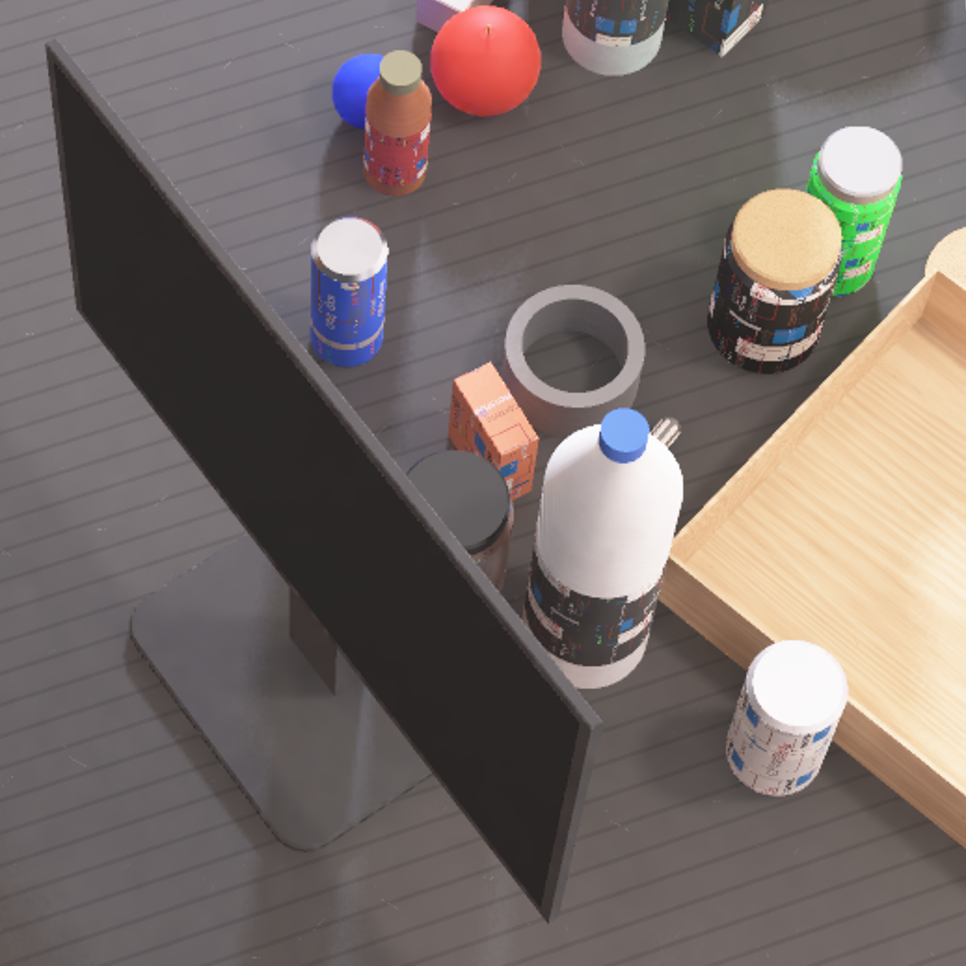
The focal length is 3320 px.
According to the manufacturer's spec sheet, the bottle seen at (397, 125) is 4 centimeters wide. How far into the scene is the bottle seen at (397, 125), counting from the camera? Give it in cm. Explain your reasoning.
Actual size ≈ 4.0 cm (your figure)
Endpoints: (365, 121), (428, 125)
Size in pixels = sqrt((428 - 365)^2 + (125 - 121)^2) = 63 px
Distance = focal length * actual size / size in pixels = 3320 * 4.0 / 63 = 210.8 cm
